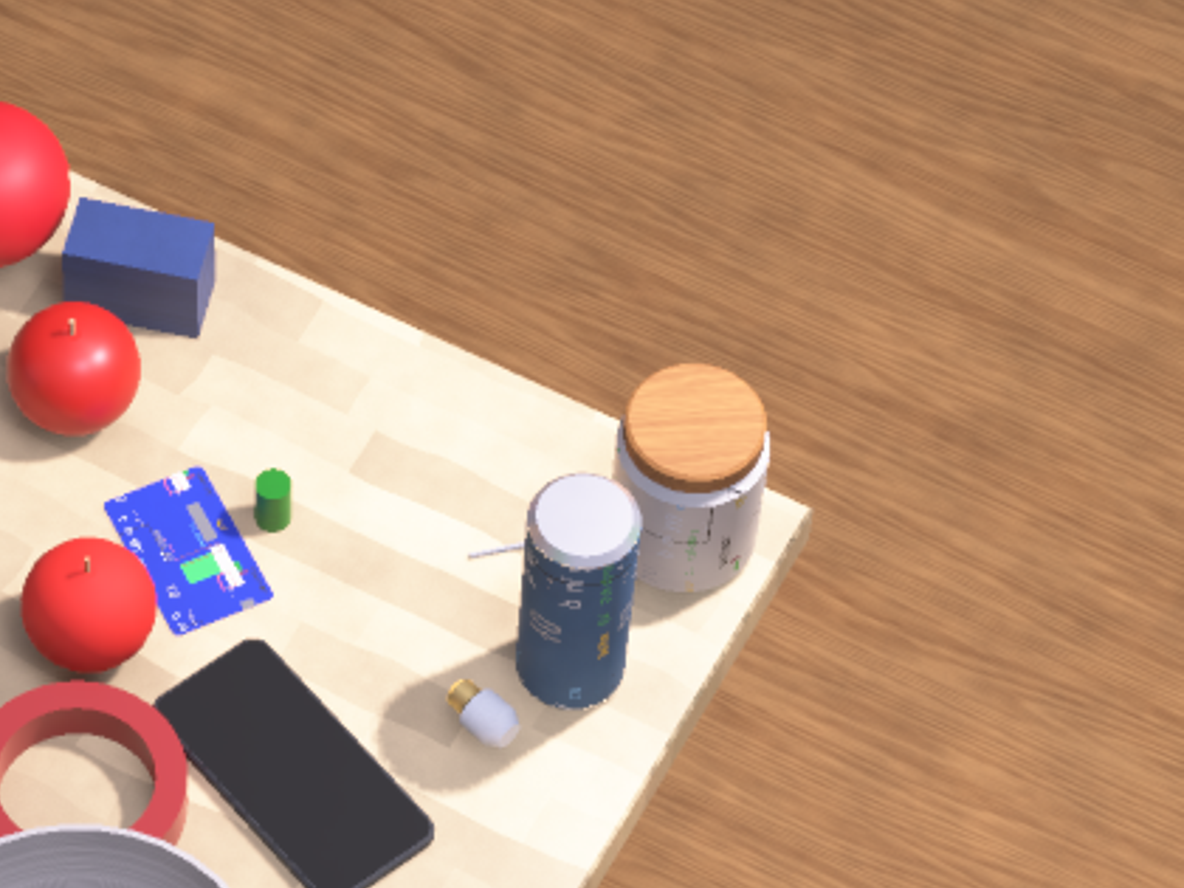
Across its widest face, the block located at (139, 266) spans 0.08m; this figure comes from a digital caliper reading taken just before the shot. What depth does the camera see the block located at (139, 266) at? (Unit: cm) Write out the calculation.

Real size ≈ 8.0 cm (from the question)
Endpoints: (62, 252), (212, 282)
Apparent size = √((212 − 62)² + (282 − 252)²) = 153 px
Focal length ≈ 5550 px
Distance from the camera = focal length × real size / apparent size = 5550 × 8.0 / 153 = 290.2 cm
